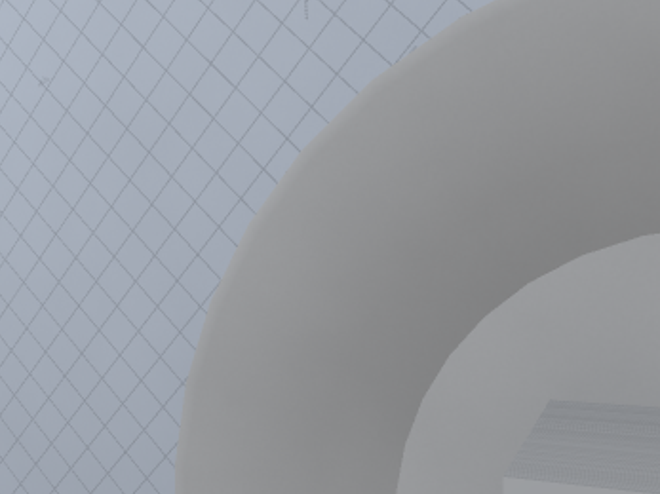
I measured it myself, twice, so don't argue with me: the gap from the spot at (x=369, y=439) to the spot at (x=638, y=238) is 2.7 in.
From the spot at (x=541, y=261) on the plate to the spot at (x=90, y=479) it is 5.3 in.
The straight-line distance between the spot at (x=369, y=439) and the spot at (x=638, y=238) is 2.7 in.
